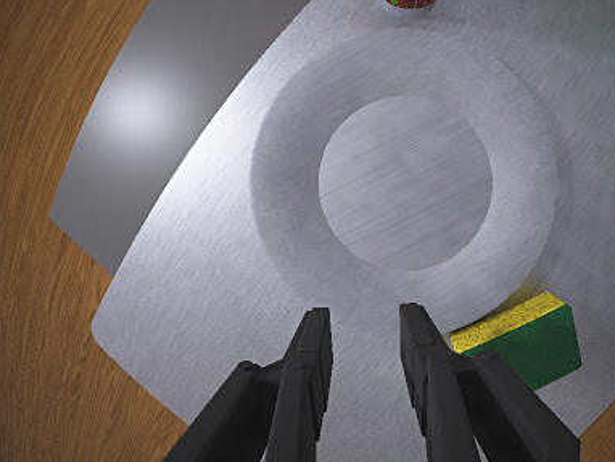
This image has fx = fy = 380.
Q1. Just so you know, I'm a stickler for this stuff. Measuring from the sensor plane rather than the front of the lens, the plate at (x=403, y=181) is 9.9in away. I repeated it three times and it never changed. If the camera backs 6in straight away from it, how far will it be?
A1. 15.9in.

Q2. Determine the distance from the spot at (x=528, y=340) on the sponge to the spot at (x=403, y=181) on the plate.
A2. ~5.6in.

